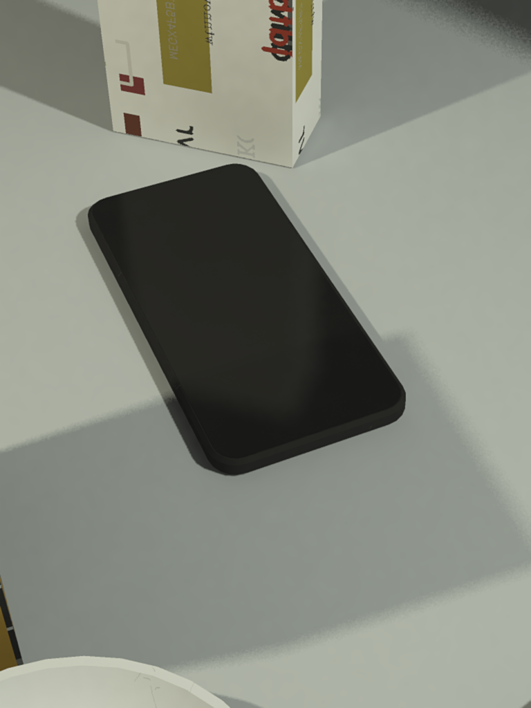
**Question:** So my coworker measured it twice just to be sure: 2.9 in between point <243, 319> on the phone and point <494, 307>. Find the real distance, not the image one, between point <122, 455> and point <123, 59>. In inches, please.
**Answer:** 5.6 in

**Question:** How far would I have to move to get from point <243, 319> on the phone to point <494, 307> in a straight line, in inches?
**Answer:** 2.9 in

